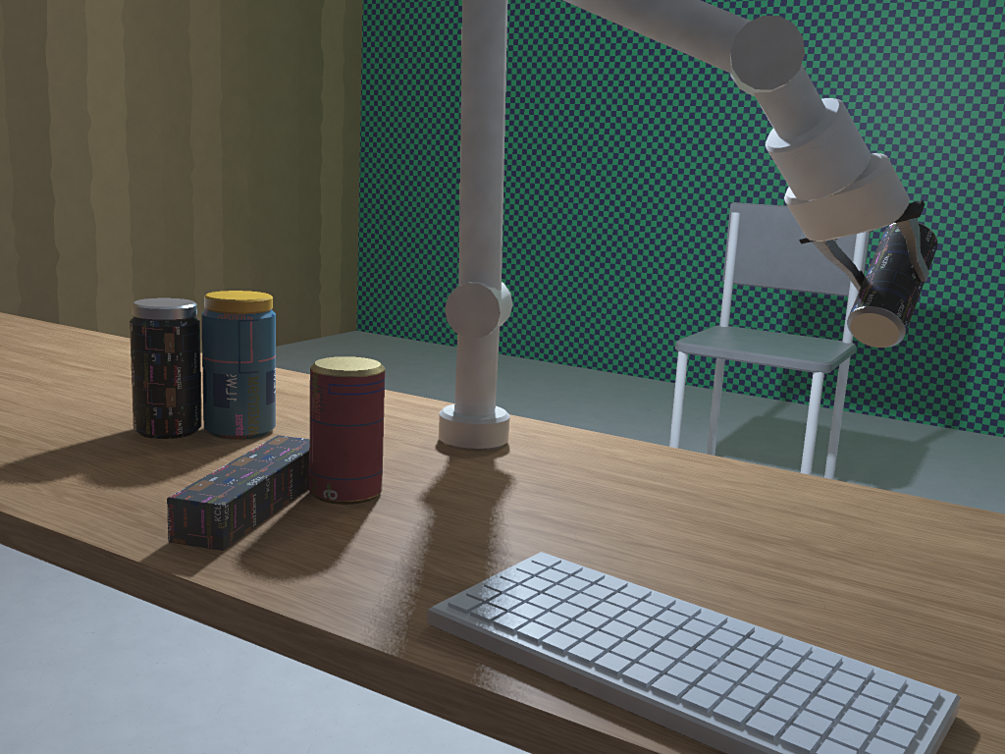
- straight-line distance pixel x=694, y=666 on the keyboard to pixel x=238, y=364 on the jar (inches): 23.9
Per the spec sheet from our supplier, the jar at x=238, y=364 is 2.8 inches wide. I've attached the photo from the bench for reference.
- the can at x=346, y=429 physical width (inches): 2.4
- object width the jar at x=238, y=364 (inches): 2.8
